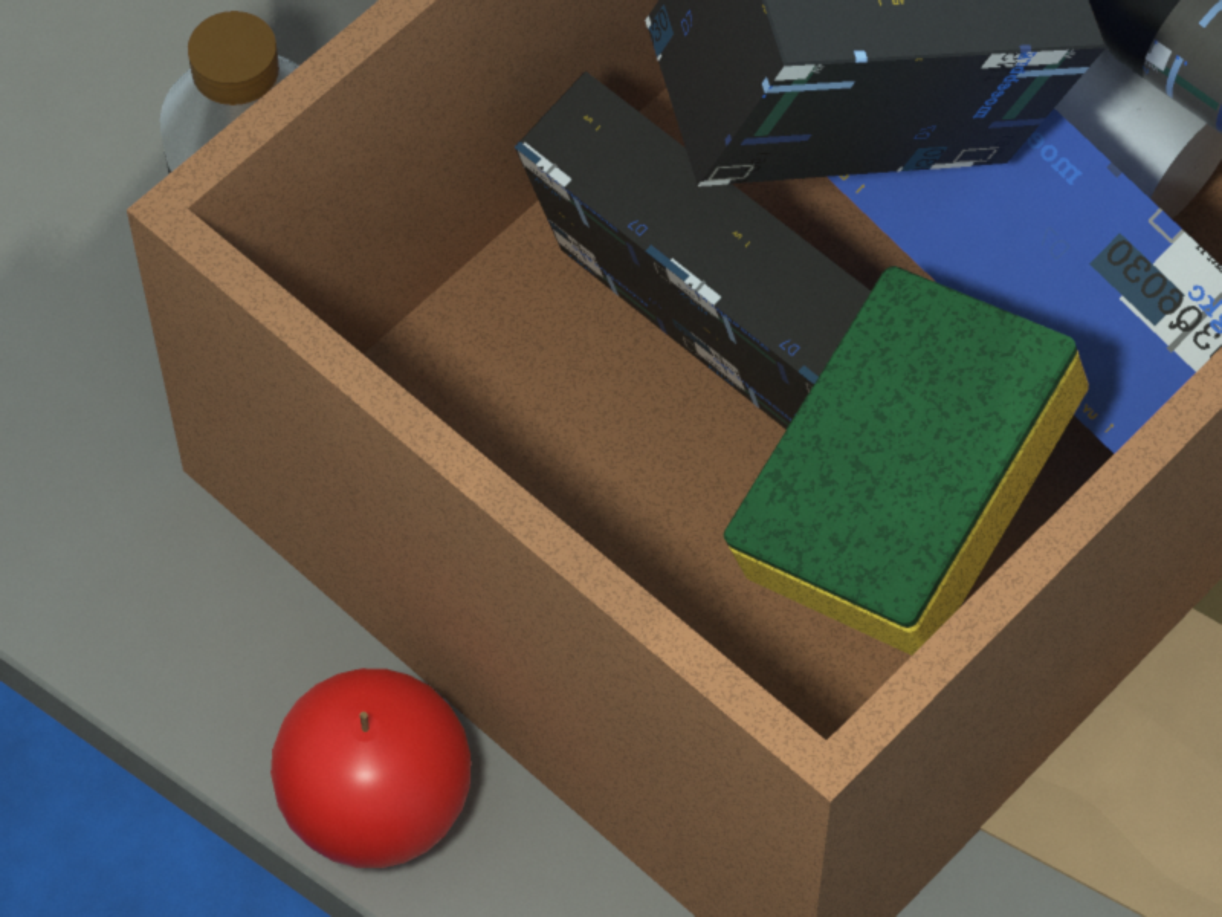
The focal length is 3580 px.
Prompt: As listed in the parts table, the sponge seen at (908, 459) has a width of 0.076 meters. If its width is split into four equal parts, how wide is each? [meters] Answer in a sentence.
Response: Going by the figure you gave, it's 0.019 meters.

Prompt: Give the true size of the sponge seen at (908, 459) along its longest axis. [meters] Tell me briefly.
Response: 0.114 meters end to end.

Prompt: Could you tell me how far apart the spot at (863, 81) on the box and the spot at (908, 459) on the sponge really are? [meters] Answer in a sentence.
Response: I get 0.12 meters.

